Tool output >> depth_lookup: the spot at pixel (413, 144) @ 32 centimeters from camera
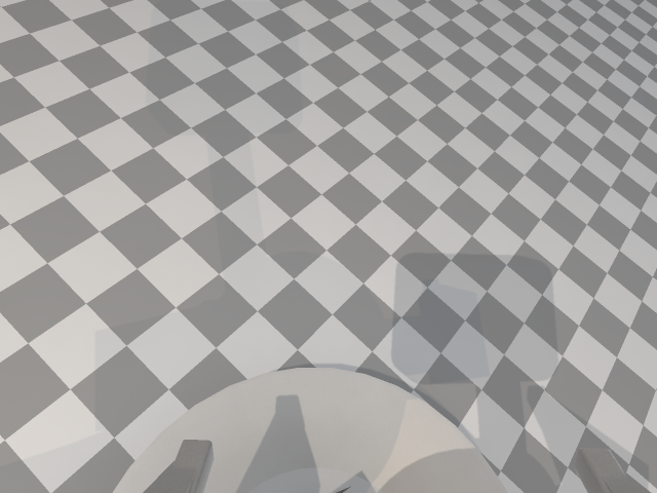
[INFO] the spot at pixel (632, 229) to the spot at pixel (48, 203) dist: 35 centimeters
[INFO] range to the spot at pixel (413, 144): 32 centimeters
